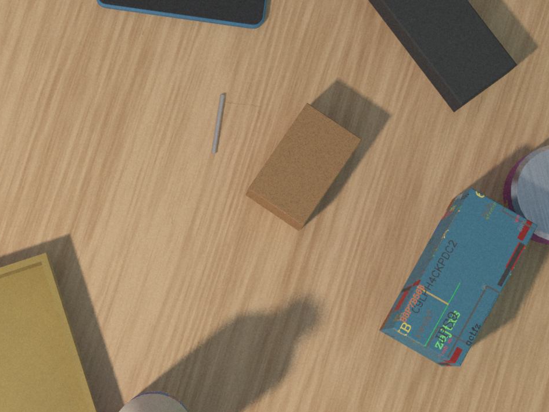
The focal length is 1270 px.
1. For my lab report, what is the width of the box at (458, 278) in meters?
For the box at (458, 278), the width is 0.077 m.
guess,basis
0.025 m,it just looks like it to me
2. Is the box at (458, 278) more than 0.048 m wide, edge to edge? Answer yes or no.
Yes.
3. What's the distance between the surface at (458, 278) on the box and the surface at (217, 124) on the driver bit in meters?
The straight-line distance between the surface at (458, 278) on the box and the surface at (217, 124) on the driver bit is 0.251 m.
